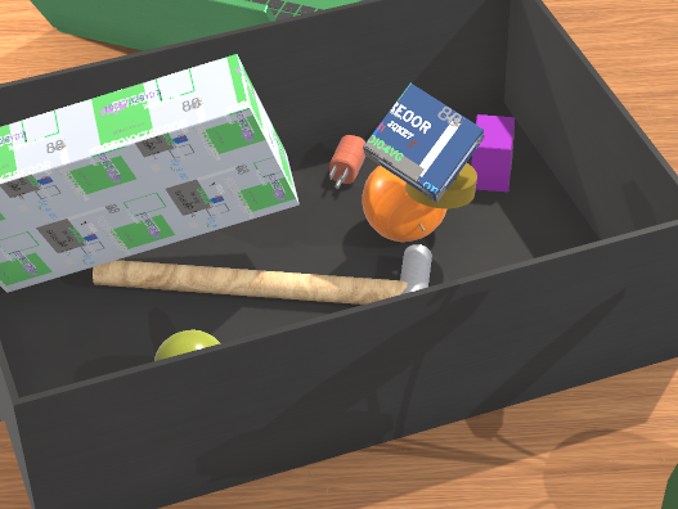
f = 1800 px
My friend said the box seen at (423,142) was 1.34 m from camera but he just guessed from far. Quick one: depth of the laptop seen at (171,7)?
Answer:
Around 1.82 m
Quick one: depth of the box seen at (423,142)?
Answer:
Around 1.63 m
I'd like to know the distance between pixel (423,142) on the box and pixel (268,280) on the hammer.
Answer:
Around 0.2 m
